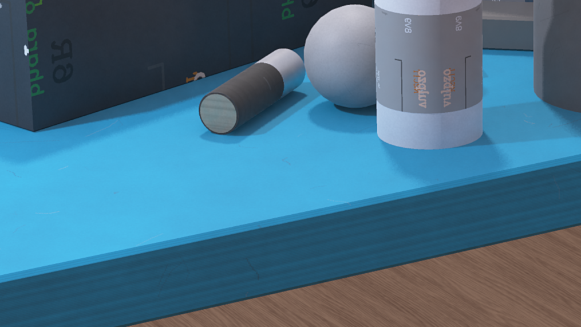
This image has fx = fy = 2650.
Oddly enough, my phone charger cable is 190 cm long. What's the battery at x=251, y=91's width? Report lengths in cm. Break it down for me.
Depth ≈ 108.9 cm
Opposite edges: (240, 73), (264, 109)
Apparent span = √((264 − 240)² + (109 − 73)²) = 43 px
Real span = depth × apparent span / focal length = 108.9 × 43 / 2650 = 1.8 cm
